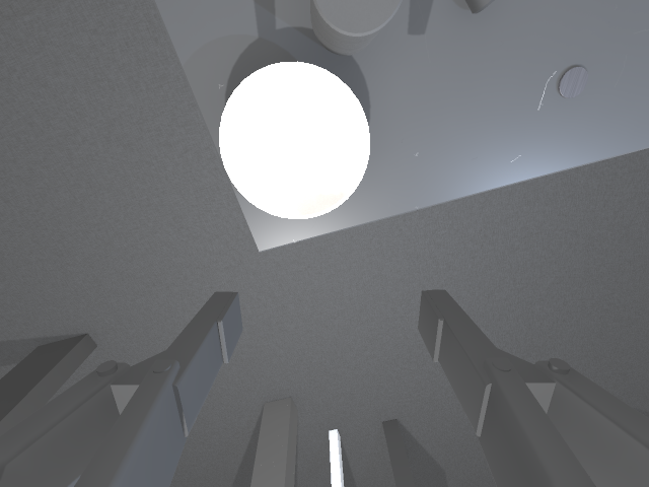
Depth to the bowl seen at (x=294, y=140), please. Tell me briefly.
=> Roughly 23cm.
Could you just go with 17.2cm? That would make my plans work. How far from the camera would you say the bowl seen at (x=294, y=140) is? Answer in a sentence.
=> It's roughly 23cm from the lens.
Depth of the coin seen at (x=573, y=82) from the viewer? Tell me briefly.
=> Depth: 22.2cm.
